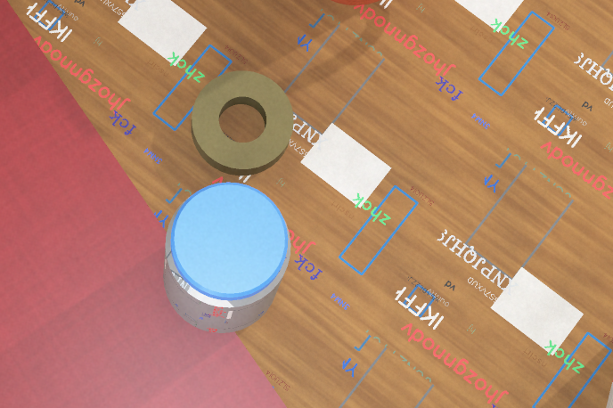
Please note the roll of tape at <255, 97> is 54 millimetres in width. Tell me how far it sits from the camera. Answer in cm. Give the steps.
Actual size = 5.4 cm, as given
Edges: (194, 107), (289, 139)
Size in pixels = sqrt((289 - 194)**2 + (139 - 107)**2) = 100 px
Focal length ~ 1870 px
Depth = focal length * actual size / size in pixels = 1870 * 5.4 / 100 = 101.0 cm
